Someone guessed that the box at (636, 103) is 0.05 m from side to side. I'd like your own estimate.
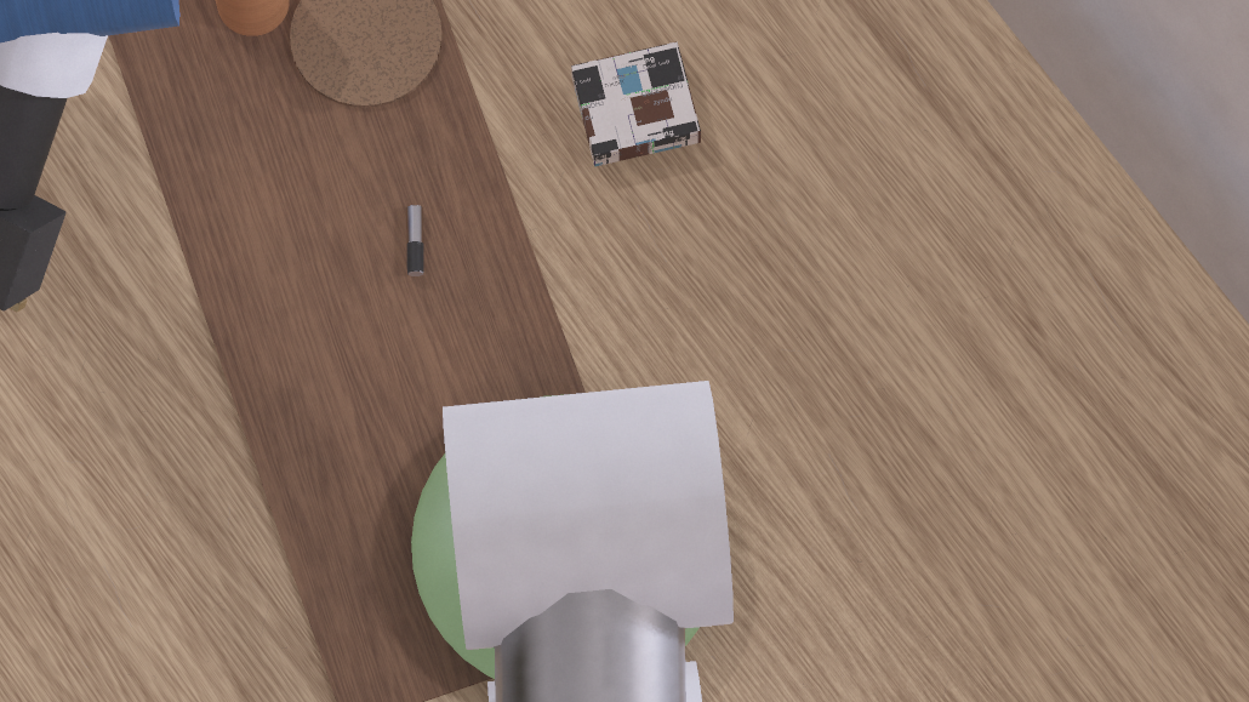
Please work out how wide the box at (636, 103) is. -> Measured across, the box at (636, 103) comes to 0.07 m.
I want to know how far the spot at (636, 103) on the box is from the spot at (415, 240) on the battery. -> A straight line from the spot at (636, 103) on the box to the spot at (415, 240) on the battery would be 0.16 m long.
